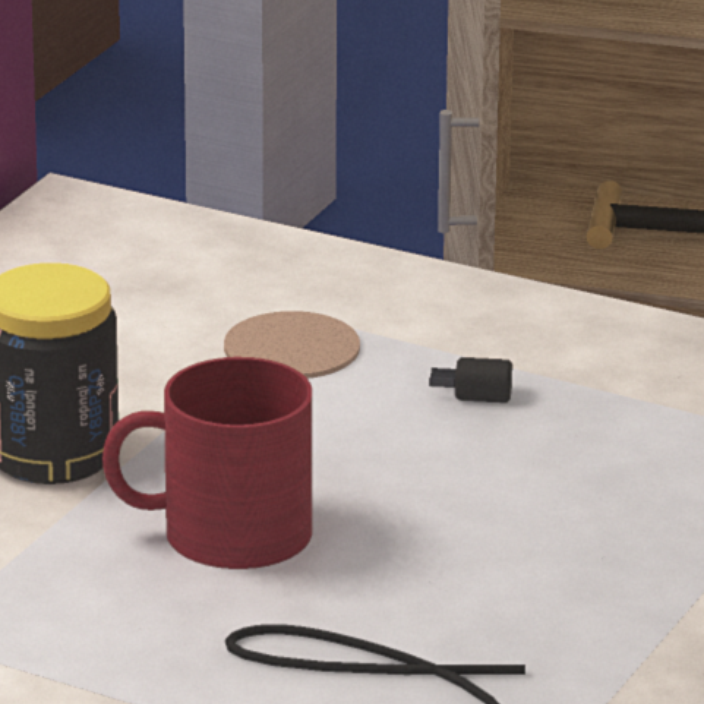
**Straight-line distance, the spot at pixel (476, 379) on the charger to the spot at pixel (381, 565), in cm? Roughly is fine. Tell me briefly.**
Estimated: 21 cm.

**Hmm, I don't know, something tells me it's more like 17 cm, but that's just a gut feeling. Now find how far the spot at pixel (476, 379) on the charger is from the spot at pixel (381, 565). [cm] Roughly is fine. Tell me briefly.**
Approximately 21 cm.

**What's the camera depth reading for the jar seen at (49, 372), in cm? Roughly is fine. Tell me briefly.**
Estimated at 245 cm.

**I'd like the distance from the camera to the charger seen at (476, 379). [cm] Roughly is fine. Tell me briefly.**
About 257 cm from the camera.

